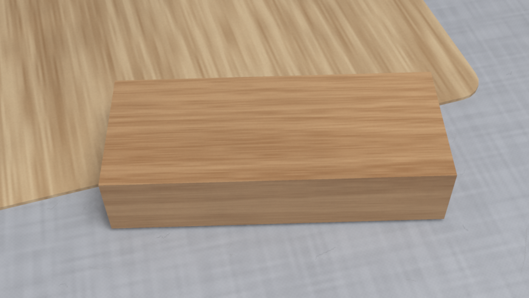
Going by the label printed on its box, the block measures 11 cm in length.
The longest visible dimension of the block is 11 cm.
